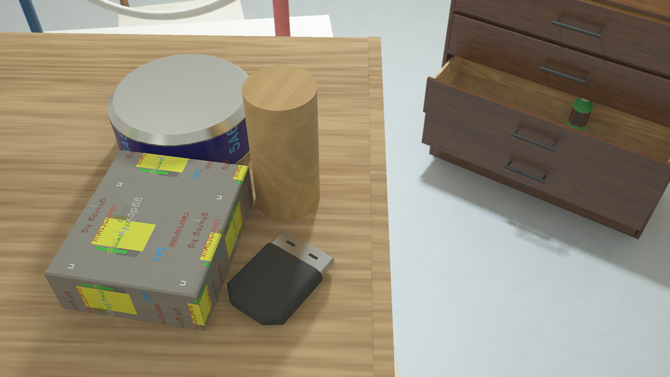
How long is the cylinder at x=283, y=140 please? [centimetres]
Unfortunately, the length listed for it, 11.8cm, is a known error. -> 8.3cm
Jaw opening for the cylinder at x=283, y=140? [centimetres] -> 3.4cm
